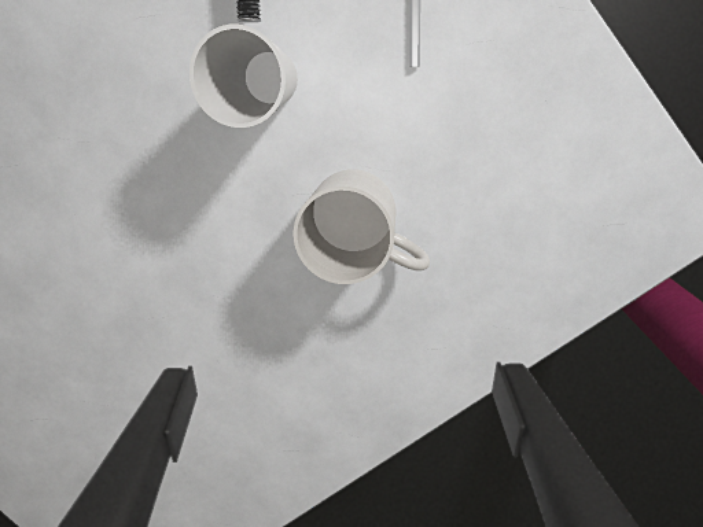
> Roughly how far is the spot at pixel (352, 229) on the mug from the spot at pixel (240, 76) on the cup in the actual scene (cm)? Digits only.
16.2
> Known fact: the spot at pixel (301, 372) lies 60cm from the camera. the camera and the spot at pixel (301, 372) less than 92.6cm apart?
Yep.
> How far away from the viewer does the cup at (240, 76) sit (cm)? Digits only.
49.5
